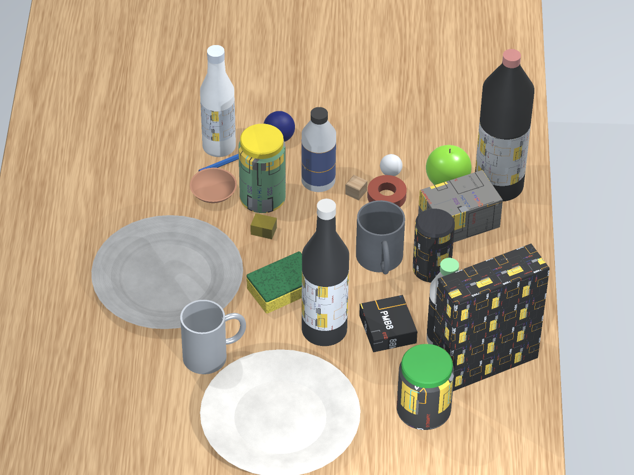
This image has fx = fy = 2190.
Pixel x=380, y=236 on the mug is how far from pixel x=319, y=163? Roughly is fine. 0.2 m
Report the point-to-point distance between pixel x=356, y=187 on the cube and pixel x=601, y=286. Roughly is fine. 0.9 m
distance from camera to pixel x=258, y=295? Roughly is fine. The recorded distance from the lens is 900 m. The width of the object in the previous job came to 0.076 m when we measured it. That 900 m doesn't fit this picture. I'd estimate 3.7 m.
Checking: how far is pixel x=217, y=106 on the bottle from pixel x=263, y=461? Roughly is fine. 0.7 m
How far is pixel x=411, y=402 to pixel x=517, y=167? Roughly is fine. 0.5 m
